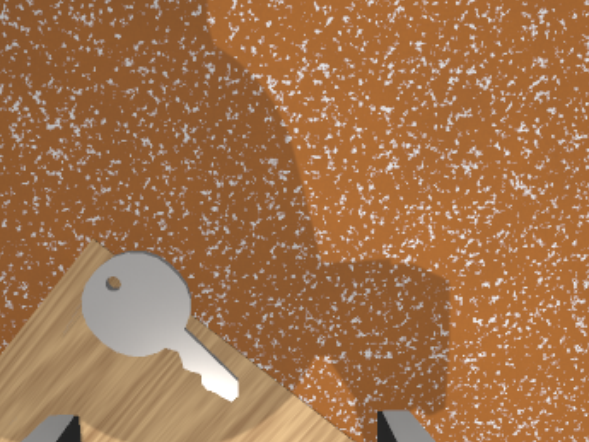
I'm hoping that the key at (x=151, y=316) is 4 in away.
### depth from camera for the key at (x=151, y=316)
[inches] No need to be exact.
5 in

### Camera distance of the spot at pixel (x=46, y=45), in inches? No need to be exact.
5 in

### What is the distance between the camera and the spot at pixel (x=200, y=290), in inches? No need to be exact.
5 in

